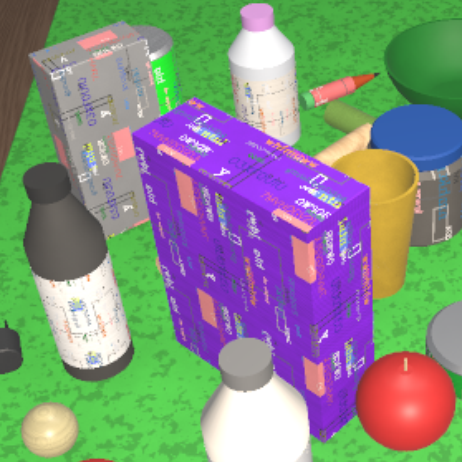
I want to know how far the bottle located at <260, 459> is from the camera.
59.1 centimetres
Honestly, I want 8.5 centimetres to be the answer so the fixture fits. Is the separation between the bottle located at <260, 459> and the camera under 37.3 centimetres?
no
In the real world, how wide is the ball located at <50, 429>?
3.8 centimetres
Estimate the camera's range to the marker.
105.8 centimetres
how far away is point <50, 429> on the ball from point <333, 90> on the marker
49.6 centimetres
